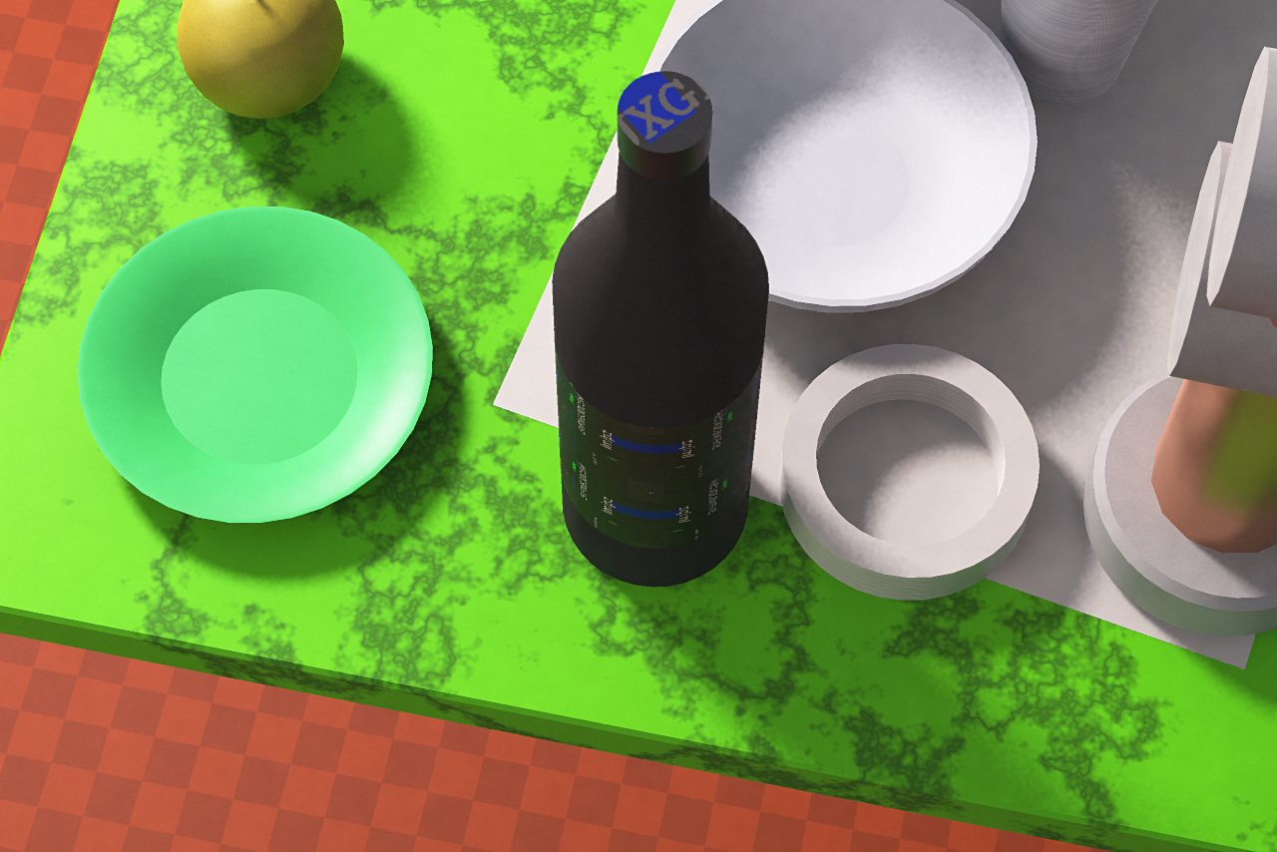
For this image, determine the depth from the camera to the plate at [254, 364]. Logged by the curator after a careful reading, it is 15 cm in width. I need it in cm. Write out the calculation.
Real size ≈ 15.0 cm (as stated)
Edges: (78, 364), (431, 364)
Apparent size = 431 − 78 = 353 px
Focal length ≈ 2880 px
Distance from the camera = focal length × real size ÷ apparent size = 2880 × 15.0 ÷ 353 = 122.4 cm
